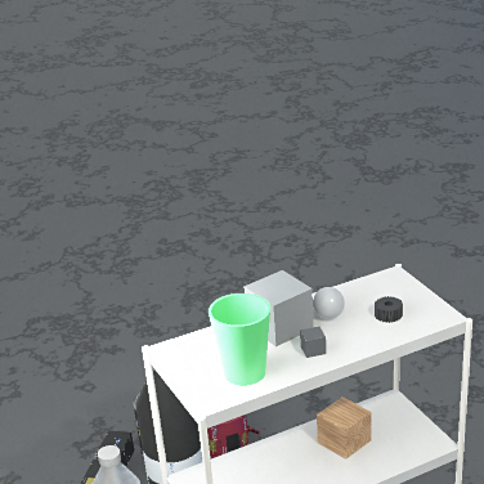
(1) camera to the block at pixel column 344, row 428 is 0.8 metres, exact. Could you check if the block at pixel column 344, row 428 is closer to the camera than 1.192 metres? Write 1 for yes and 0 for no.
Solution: 1
